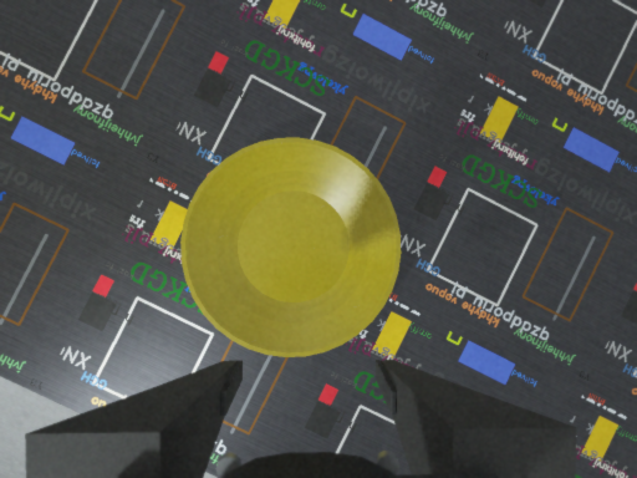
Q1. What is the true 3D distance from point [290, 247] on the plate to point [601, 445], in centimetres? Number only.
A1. 28.1

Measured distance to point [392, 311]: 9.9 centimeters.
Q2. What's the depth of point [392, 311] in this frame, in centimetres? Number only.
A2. 9.9

